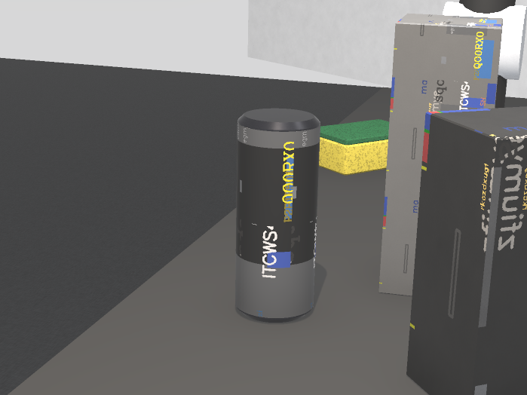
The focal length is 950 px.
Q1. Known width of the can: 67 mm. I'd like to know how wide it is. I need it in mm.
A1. 67

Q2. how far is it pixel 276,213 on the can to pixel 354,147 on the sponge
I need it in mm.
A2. 522

